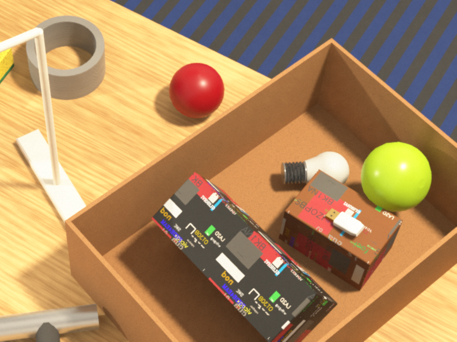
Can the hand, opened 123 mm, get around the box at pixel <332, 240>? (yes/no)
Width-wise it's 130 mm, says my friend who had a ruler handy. no
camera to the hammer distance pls 1263 mm
